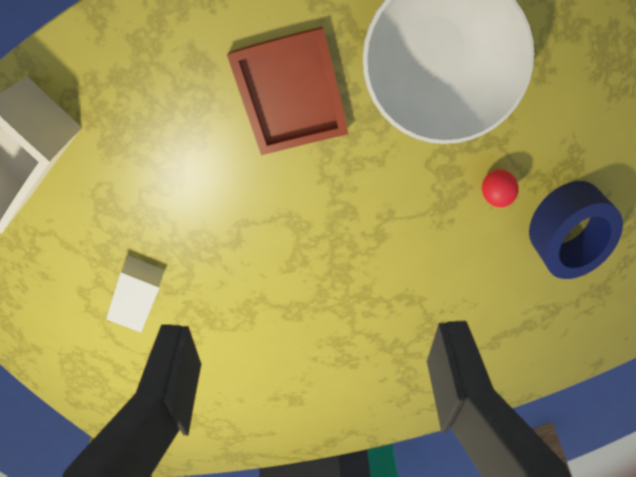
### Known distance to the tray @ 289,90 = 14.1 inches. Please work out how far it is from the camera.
14.1 inches

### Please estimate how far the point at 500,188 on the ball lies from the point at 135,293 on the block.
16.2 inches

